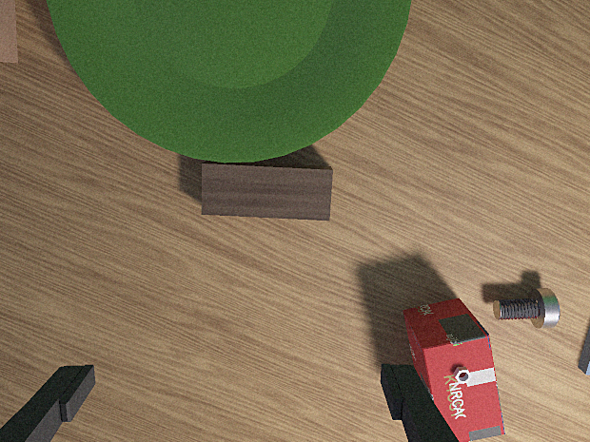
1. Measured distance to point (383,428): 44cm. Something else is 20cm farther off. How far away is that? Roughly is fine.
64cm.
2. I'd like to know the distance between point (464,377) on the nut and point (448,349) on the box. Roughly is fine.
2cm.
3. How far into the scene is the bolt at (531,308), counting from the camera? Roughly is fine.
39cm.
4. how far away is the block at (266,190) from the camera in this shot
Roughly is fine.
37cm.
